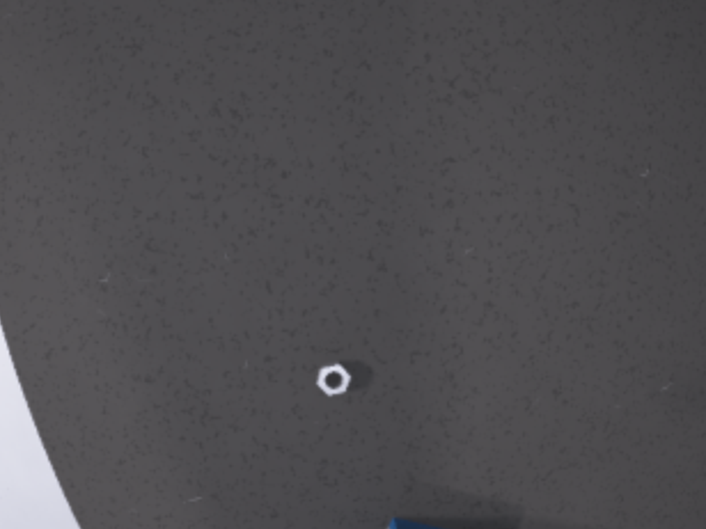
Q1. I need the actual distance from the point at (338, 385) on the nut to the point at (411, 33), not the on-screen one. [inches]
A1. About 6.4 inches

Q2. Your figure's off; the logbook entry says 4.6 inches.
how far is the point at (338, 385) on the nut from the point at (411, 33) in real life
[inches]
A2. 4.6 inches

